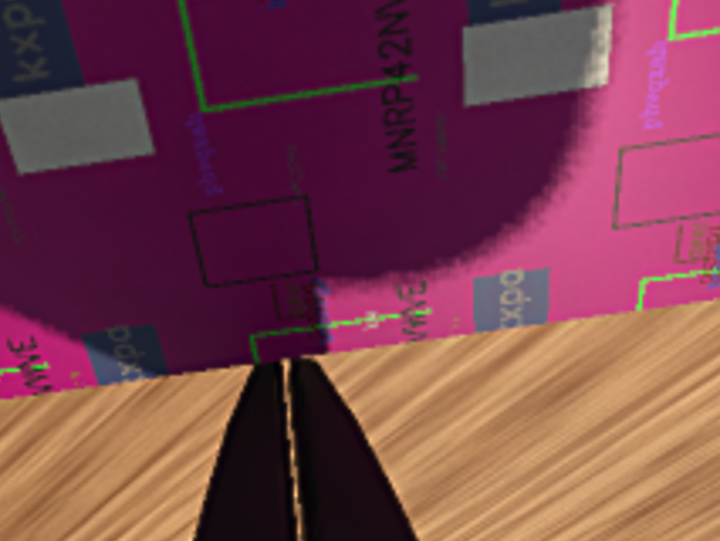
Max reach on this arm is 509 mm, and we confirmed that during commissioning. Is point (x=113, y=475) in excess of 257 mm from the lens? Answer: no
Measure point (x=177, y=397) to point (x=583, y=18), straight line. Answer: around 90 mm
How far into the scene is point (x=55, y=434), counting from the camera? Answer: around 164 mm
